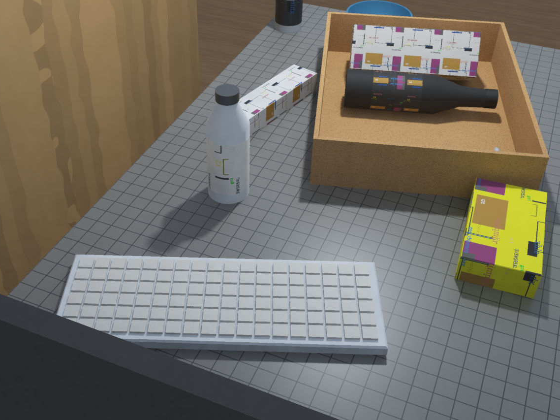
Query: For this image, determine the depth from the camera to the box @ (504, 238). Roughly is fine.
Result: Maybe 82 centimeters.
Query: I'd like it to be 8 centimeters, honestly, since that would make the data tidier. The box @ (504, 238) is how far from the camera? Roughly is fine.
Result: Roughly 82 centimeters.
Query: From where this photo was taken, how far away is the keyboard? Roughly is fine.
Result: Around 77 centimeters.
